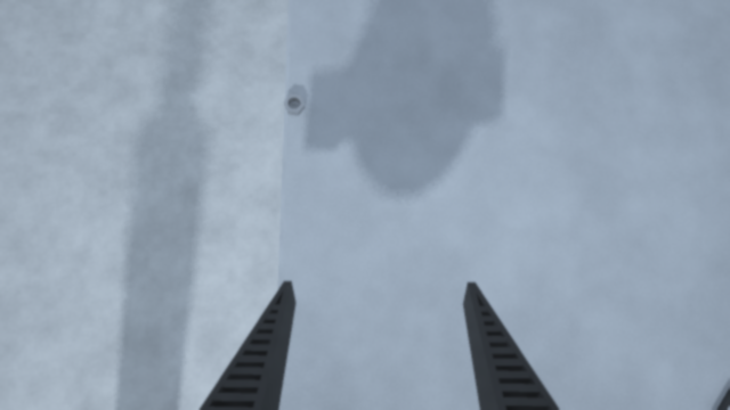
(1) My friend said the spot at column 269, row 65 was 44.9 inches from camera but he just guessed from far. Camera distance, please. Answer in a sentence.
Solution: I'd estimate 34.7 inches.
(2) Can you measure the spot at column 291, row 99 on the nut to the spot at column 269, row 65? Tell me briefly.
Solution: 28.4 inches or so.
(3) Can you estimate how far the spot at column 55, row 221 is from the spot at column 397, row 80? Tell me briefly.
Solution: About 32.1 inches apart.
